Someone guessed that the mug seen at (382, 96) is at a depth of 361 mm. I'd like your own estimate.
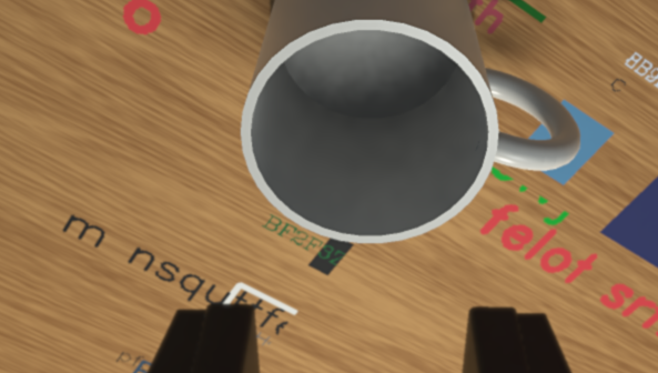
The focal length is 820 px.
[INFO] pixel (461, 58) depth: 230 mm
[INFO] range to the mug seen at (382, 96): 326 mm
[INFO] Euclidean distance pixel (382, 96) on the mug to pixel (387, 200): 61 mm
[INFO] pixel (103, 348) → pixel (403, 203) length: 210 mm
